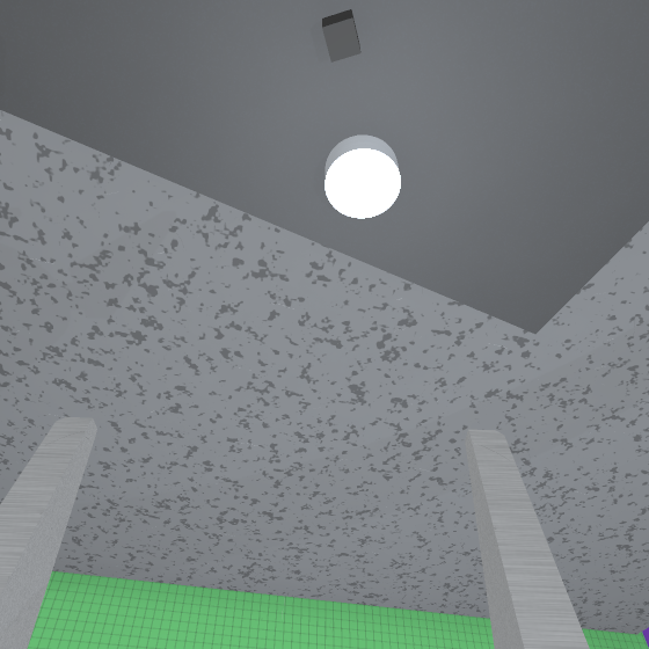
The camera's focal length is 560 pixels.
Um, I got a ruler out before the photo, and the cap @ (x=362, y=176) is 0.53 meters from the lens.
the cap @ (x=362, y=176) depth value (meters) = 0.53
